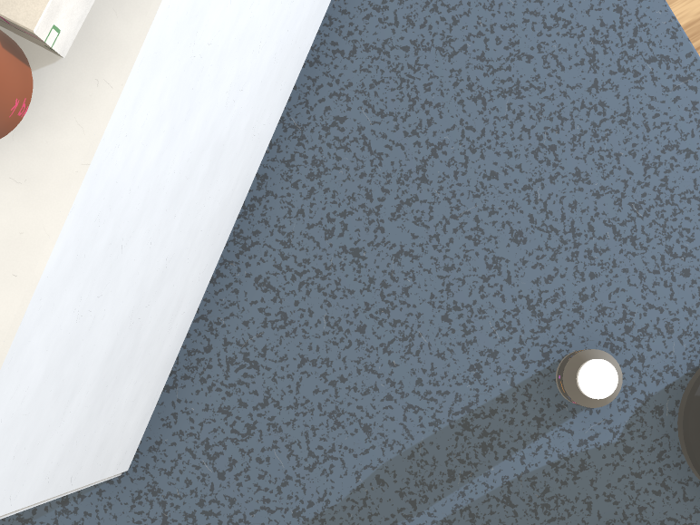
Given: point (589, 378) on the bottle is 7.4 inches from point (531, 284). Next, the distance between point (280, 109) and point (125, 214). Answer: 21.4 inches
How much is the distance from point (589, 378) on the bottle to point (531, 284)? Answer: 7.4 inches
